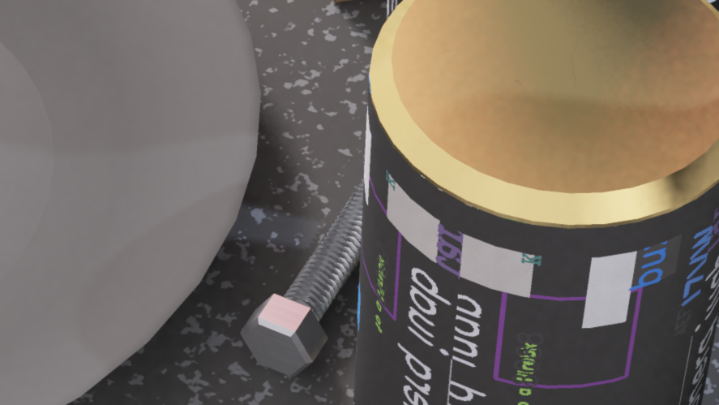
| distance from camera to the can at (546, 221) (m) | 0.5 |
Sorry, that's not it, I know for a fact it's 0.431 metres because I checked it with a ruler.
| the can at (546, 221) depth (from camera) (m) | 0.431 |
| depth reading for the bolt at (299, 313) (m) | 0.519 |
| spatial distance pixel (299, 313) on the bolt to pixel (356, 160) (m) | 0.055 |
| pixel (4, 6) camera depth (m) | 0.583 |
